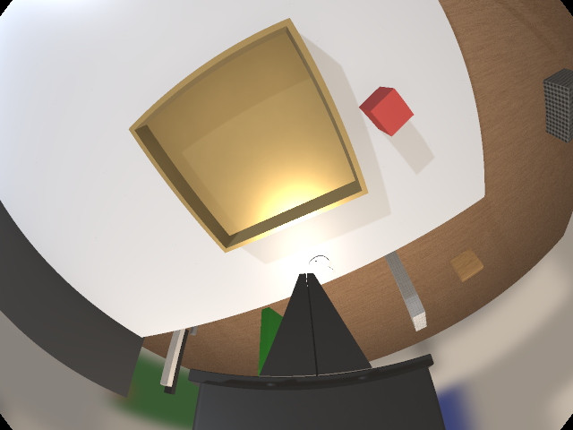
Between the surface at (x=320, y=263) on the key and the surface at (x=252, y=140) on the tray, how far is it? around 202 mm
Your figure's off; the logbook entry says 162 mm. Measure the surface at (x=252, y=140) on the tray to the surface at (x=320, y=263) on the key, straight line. 162 mm
